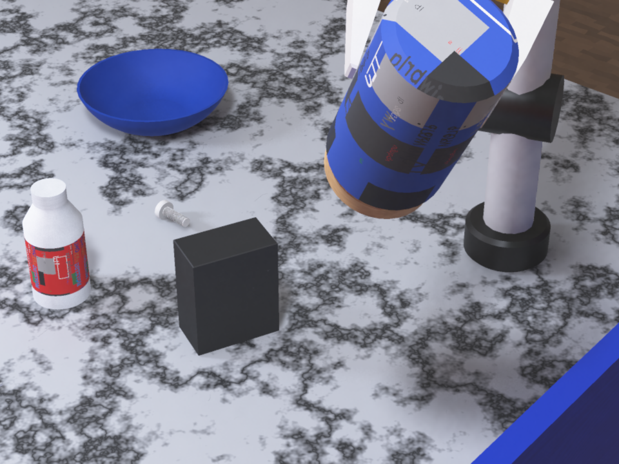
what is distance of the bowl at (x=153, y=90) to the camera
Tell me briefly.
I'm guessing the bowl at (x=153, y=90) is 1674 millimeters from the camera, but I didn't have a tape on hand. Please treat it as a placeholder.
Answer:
Seen from the camera, the bowl at (x=153, y=90) lies at a depth of 1520 millimeters.
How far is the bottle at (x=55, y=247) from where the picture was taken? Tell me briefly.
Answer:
Seen from the camera, the bottle at (x=55, y=247) lies at a depth of 1169 millimeters.
